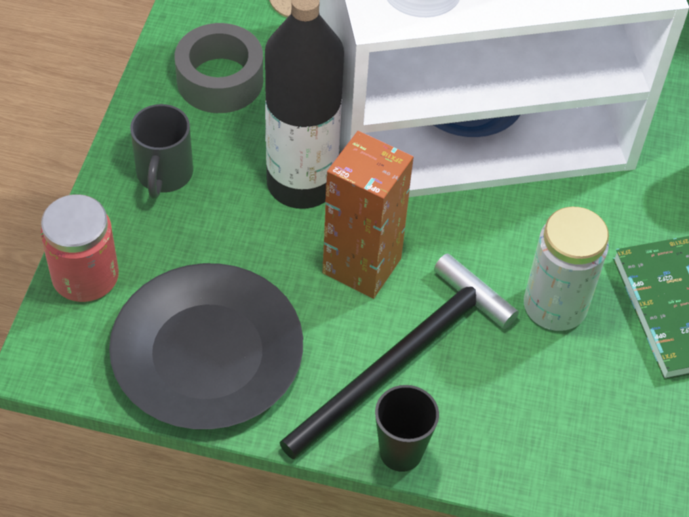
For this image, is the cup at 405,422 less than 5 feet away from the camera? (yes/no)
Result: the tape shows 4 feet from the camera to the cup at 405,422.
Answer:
yes
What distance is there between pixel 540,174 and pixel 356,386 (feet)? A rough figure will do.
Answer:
1
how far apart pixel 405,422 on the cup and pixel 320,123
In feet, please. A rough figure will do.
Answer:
1
